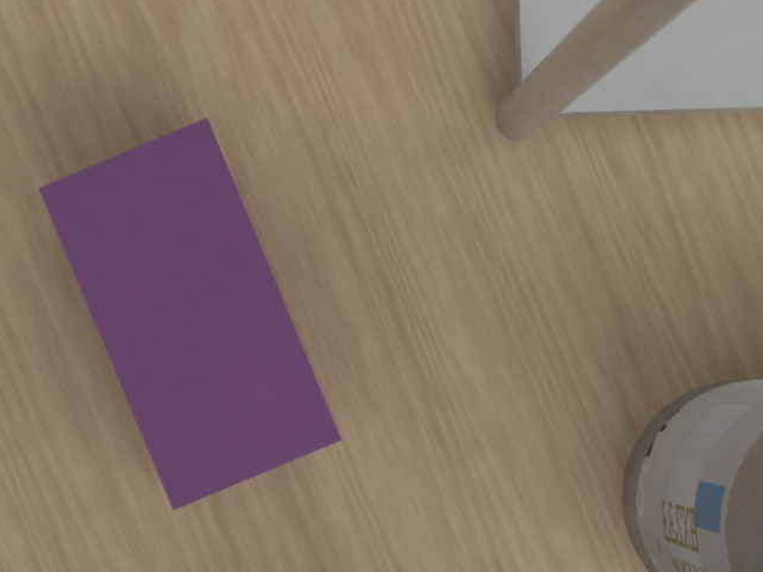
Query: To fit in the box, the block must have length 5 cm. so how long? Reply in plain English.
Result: Around 6.5 cm long.
